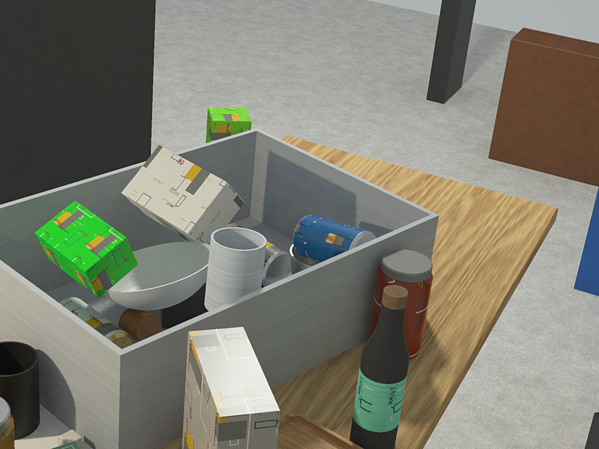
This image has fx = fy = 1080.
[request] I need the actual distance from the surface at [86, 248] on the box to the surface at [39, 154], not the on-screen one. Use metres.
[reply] approx. 0.68 m
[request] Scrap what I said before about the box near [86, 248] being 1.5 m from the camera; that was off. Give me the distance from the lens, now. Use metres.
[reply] approx. 1.45 m
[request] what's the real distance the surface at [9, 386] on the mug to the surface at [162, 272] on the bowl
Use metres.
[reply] approx. 0.34 m
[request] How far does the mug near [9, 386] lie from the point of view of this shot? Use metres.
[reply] approx. 1.31 m
